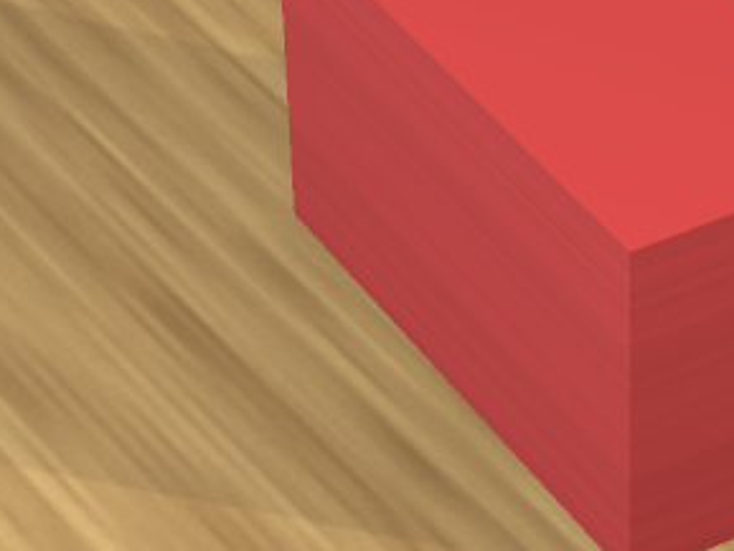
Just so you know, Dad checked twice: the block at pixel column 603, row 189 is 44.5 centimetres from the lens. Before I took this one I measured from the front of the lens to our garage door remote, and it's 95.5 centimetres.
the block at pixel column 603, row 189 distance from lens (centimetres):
44.5
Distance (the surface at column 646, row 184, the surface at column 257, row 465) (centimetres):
6
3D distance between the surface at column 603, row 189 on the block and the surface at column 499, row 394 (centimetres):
4
